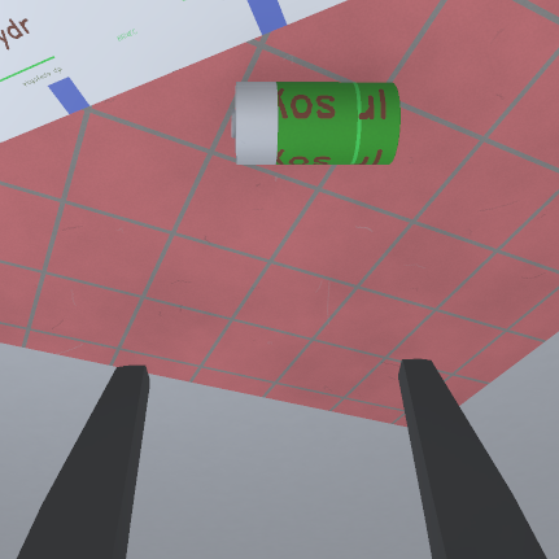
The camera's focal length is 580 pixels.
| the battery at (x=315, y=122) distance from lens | 17 cm |
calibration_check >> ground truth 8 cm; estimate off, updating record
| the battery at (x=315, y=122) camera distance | 8 cm |
